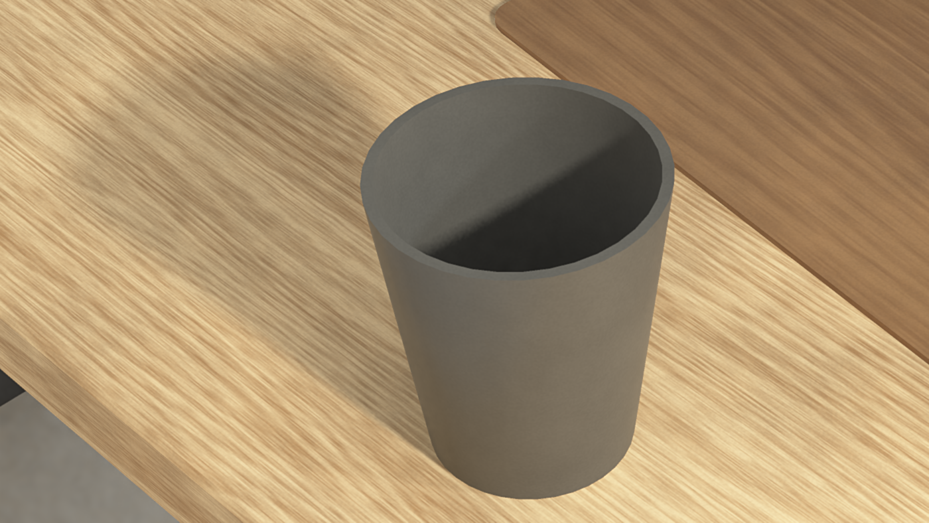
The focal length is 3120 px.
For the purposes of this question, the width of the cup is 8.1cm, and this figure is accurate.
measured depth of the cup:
87.8cm
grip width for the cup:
8.1cm
